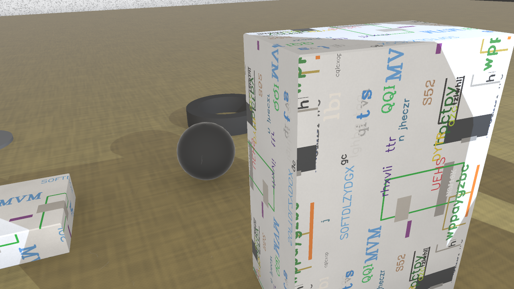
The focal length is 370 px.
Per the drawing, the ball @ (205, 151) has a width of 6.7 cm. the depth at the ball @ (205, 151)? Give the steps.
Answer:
Actual size = 6.7 cm (as stated)
Edge pixels: (179, 138), (232, 164)
Apparent size = sqrt((232 - 179)**2 + (164 - 138)**2) = 59 px
Distance = focal length * actual size / apparent size = 370 * 6.7 / 59 = 42.0 cm
